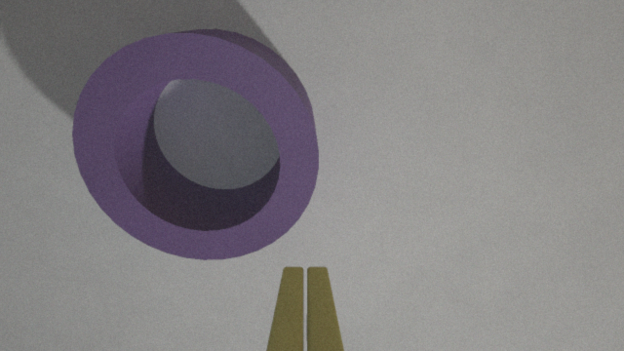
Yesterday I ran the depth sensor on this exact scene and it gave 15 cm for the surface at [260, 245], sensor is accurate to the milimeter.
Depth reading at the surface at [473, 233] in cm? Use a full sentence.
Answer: Seen from the camera, the surface at [473, 233] lies at a depth of 19.7 cm.
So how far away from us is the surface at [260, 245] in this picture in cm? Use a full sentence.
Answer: Seen from the camera, the surface at [260, 245] lies at a depth of 15 cm.
